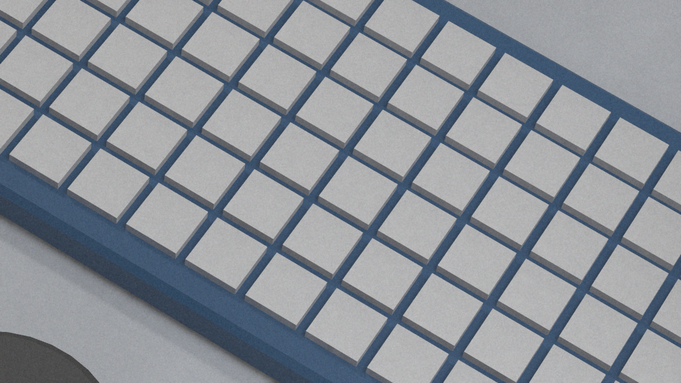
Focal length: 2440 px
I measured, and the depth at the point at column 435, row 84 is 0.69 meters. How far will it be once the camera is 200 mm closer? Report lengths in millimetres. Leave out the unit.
490

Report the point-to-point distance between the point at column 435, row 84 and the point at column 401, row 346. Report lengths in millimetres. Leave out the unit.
85

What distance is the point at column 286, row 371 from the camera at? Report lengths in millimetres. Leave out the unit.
644

